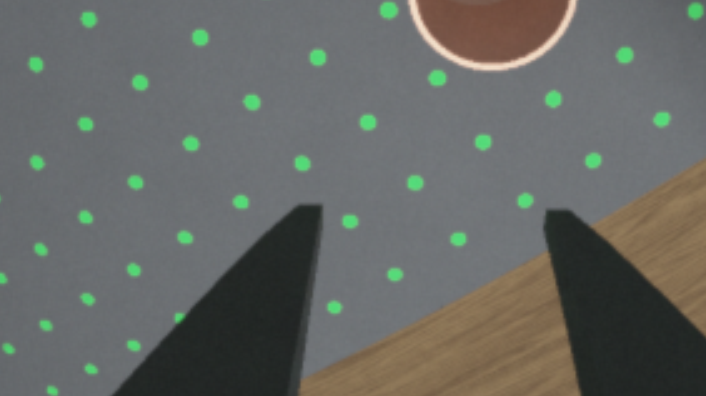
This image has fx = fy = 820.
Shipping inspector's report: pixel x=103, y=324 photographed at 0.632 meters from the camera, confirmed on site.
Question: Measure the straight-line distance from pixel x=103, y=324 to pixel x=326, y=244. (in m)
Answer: 0.202

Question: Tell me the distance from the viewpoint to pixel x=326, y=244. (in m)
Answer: 0.577

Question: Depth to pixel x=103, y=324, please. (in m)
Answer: 0.632

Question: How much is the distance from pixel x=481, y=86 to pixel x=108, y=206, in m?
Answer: 0.278

